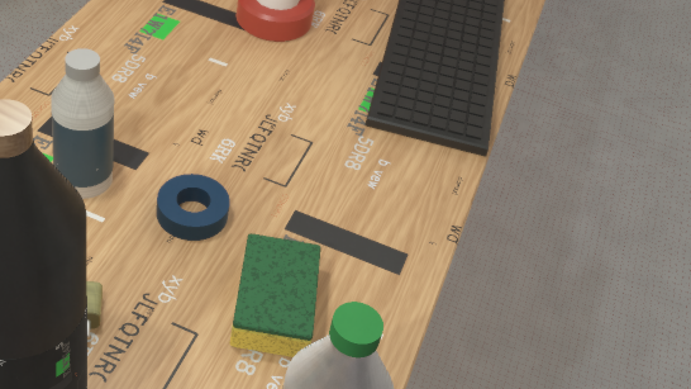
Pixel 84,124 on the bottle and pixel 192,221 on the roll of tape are 132mm apart.
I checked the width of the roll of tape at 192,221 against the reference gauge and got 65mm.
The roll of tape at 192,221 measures 65mm across.
